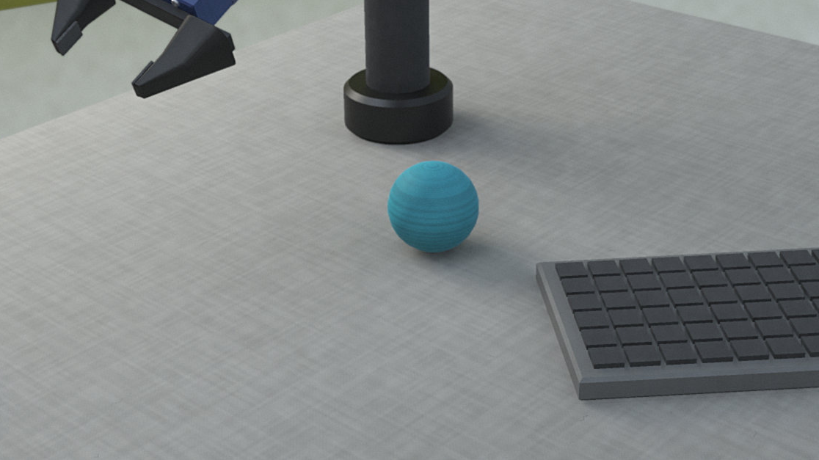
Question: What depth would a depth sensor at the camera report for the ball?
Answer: The ball sits about 91.6 cm away.

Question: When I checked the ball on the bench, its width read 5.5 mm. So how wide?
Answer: About 5.5 cm, going by the photo. Is 5.5 mm a typo?

